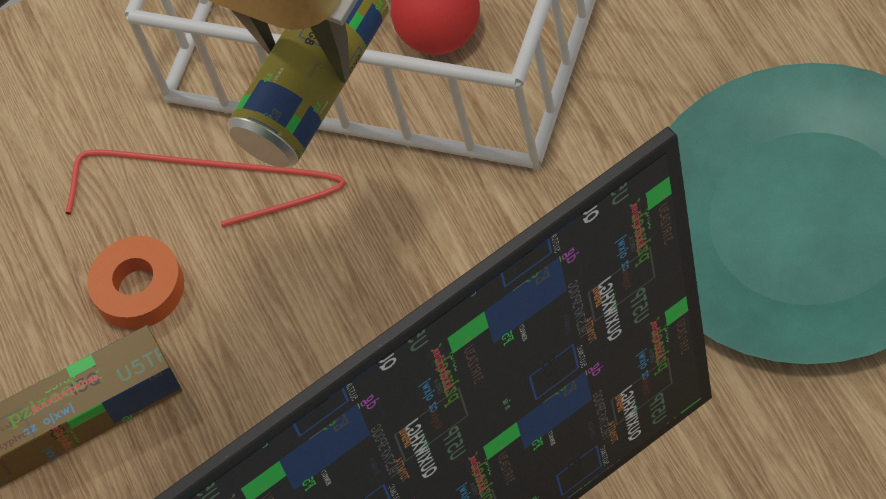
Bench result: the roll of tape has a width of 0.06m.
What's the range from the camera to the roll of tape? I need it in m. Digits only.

1.58

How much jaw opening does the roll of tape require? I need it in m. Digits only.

0.06

